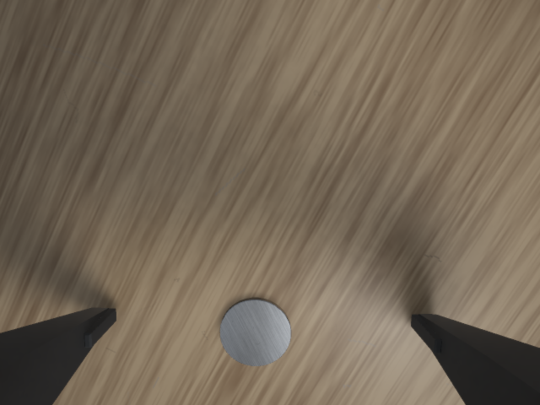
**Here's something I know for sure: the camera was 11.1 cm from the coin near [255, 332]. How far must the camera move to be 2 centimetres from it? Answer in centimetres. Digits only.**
9.1

